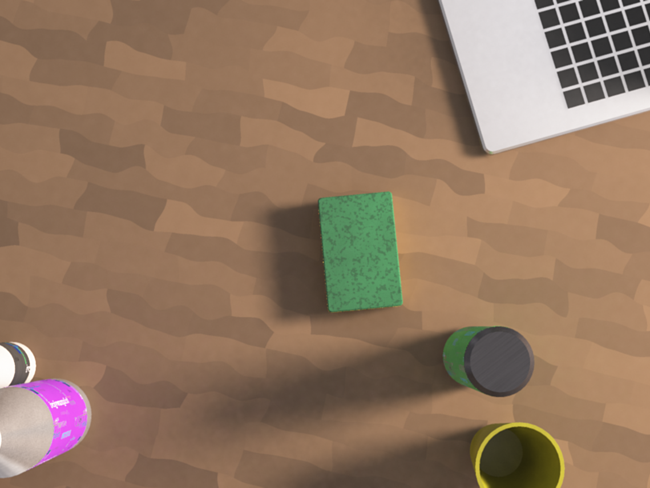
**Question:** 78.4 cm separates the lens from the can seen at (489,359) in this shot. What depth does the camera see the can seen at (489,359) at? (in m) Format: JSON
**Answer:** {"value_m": 0.784}

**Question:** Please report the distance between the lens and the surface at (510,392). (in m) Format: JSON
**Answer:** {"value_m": 0.783}

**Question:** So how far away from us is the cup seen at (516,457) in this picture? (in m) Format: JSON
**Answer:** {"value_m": 0.921}

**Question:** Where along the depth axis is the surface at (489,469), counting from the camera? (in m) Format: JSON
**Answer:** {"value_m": 0.92}

